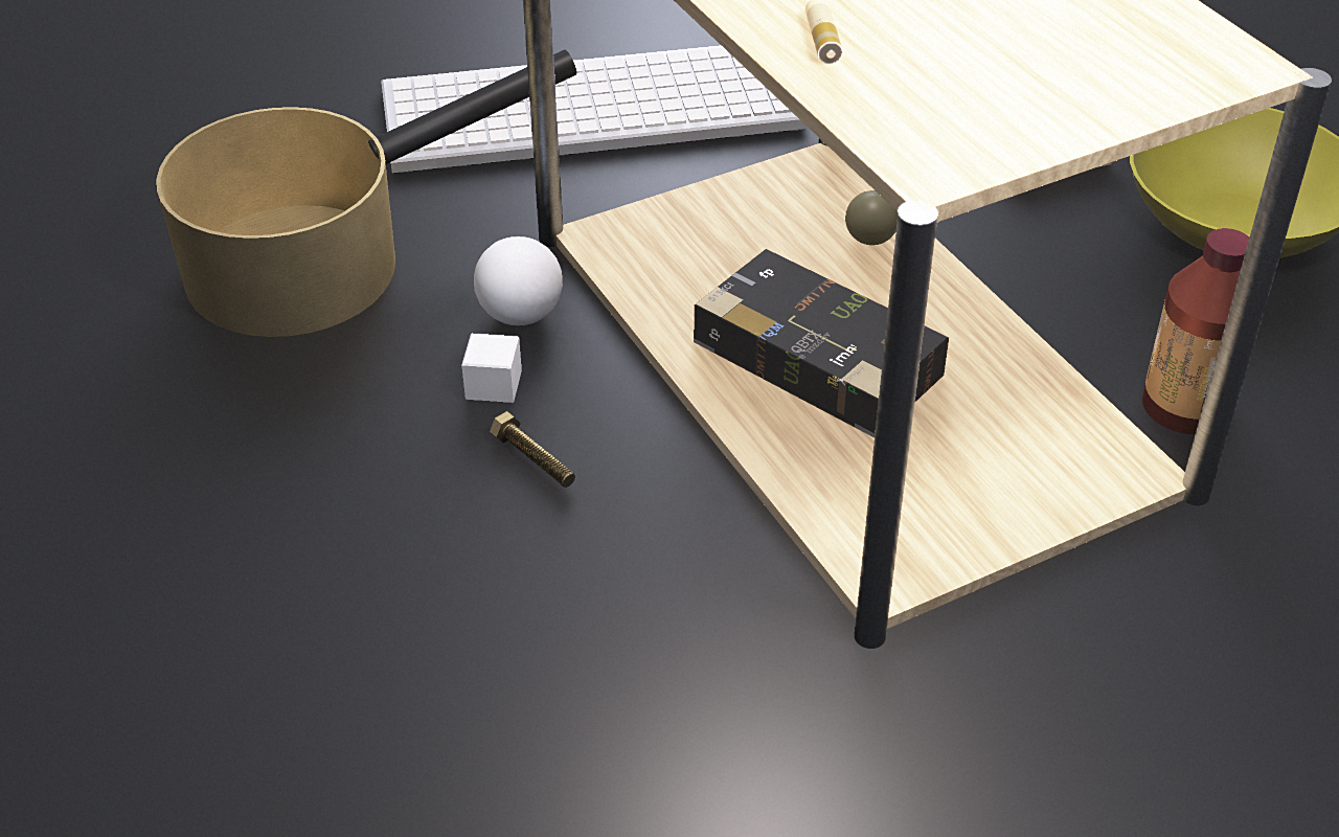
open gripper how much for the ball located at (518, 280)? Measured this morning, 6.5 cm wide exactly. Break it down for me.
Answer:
Real size ~ 6.5 cm (your figure)
Answer: 6.5 cm
